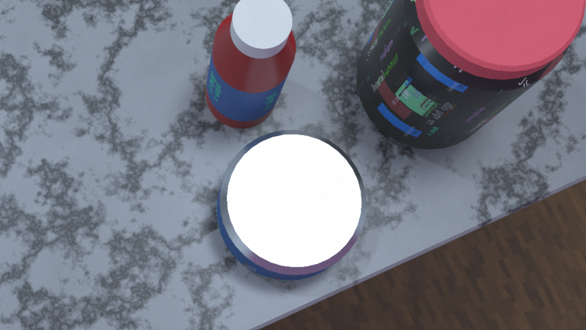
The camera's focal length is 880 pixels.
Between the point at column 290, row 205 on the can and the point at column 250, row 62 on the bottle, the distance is 0.089 m.
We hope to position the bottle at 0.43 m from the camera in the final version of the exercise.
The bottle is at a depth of 0.452 m.
